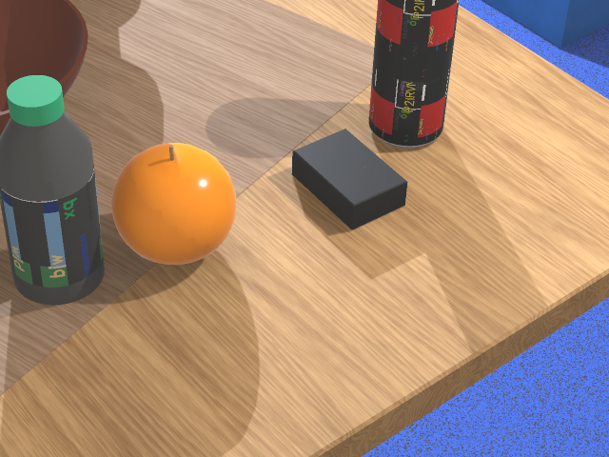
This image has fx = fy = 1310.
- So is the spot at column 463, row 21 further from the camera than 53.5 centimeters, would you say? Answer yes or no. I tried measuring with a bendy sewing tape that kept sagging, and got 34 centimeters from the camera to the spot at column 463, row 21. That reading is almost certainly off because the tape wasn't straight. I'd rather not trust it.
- yes
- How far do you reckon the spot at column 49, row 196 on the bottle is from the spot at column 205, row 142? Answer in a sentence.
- Between the spot at column 49, row 196 on the bottle and the spot at column 205, row 142, the distance is 19.7 centimeters.
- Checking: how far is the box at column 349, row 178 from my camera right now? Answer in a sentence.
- Seen from the camera, the box at column 349, row 178 lies at a depth of 85.2 centimeters.
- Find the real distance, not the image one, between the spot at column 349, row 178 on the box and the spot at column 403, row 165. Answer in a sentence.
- Taking depth into account, the spot at column 349, row 178 on the box and the spot at column 403, row 165 are 6.2 centimeters apart.
